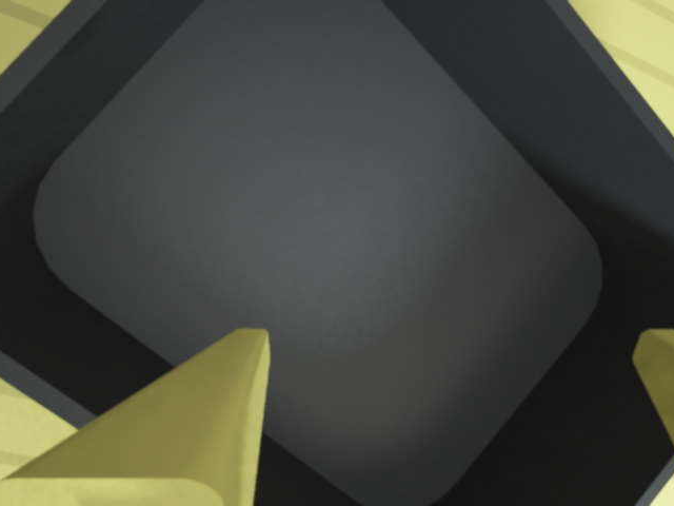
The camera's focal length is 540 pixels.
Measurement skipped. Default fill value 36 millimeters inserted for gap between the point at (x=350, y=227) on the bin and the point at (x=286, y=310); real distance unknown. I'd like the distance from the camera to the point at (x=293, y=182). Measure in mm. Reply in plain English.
About 231 millimeters from the camera.
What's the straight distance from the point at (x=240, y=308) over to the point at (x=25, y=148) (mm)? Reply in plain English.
Looks like 102 millimeters.
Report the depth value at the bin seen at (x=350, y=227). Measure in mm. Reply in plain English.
Approximately 240 millimeters.
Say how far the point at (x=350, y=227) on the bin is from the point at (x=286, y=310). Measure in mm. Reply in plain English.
My estimate is 46 millimeters.
